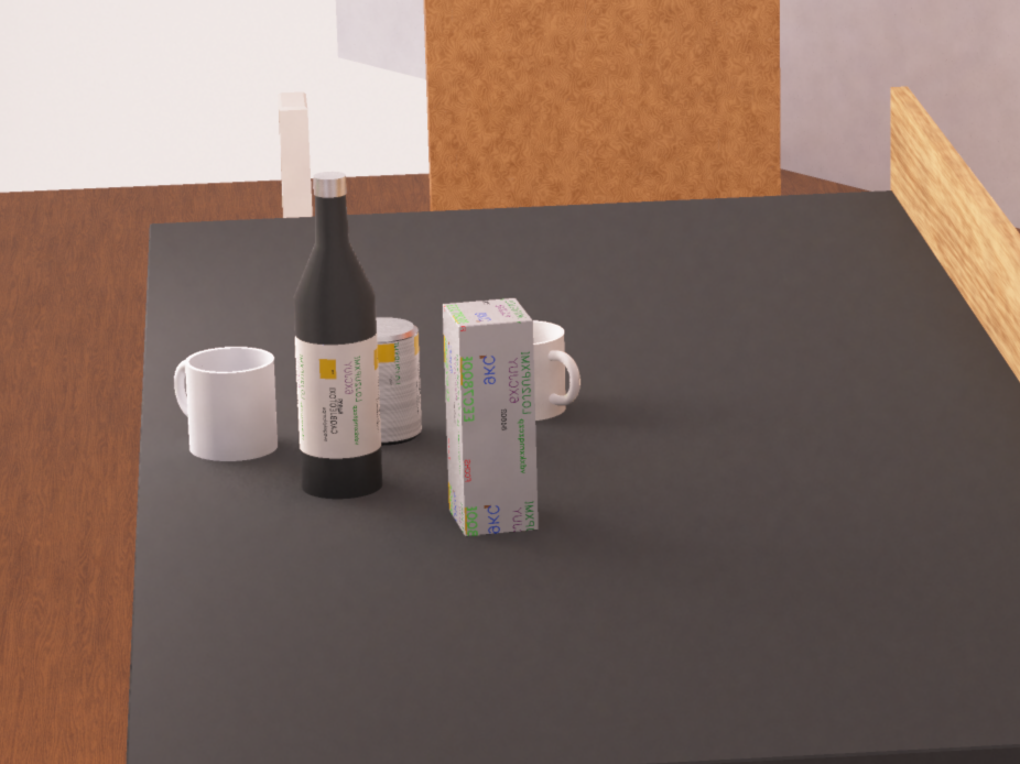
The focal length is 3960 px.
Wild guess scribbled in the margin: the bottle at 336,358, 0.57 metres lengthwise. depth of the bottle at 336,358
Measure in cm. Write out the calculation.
Real span ≈ 30.8 cm
Opposite edges: (329, 171), (343, 498)
Apparent span = √((343 − 329)² + (498 − 171)²) = 327 px
Distance = focal length × real span / apparent span = 3960 × 30.8 / 327 = 373.0 cm
